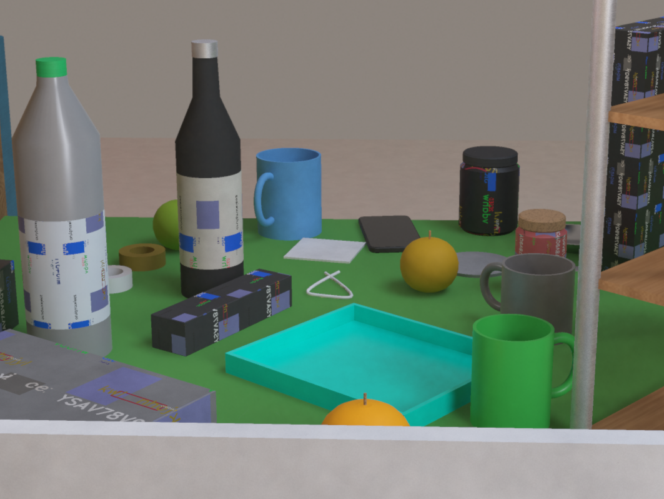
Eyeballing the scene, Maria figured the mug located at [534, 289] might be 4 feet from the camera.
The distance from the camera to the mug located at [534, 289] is 5 feet.
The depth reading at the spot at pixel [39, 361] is 4 feet.
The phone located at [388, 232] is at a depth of 6 feet.
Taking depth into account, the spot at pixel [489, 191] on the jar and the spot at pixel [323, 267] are 1 foot apart.
